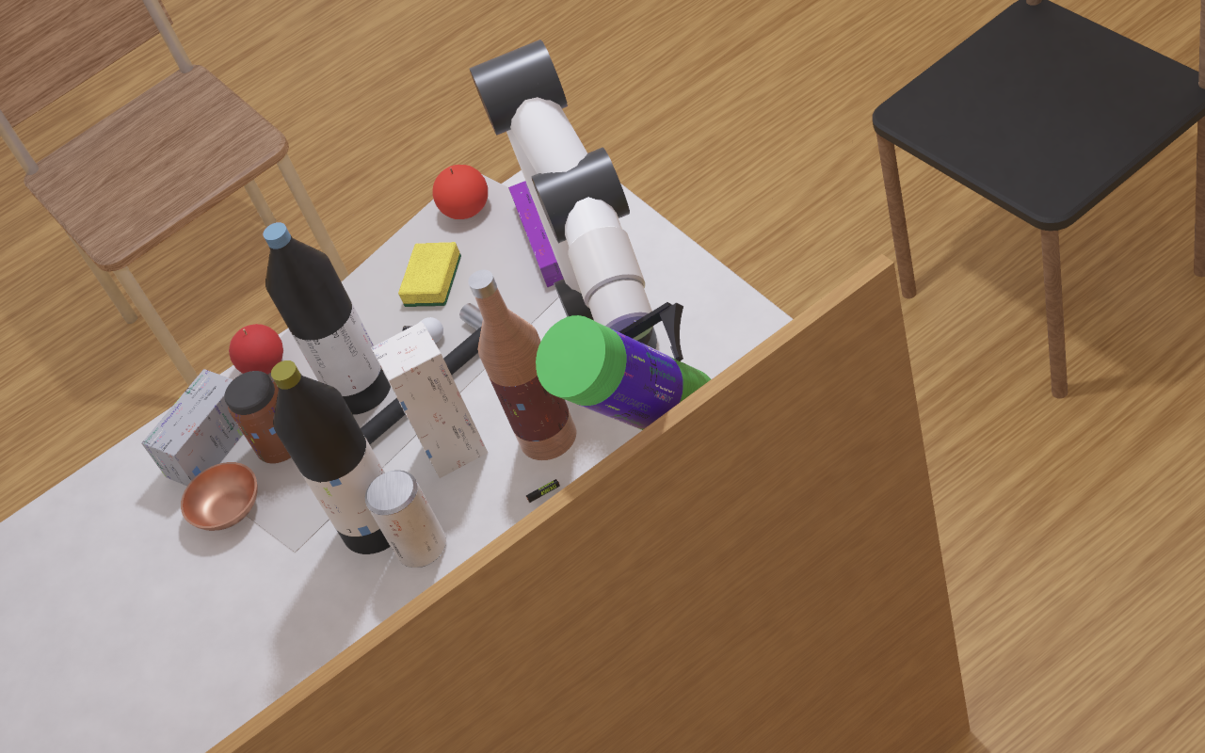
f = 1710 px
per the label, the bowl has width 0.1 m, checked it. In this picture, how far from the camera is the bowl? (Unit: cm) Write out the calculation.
True size = 10.0 cm (as stated)
Edges: (192, 525), (248, 468)
Size in pixels = sqrt((248 - 192)^2 + (525 - 468)^2) = 80 px
Depth = focal length * true size / size in pixels = 1710 * 10.0 / 80 = 213.8 cm
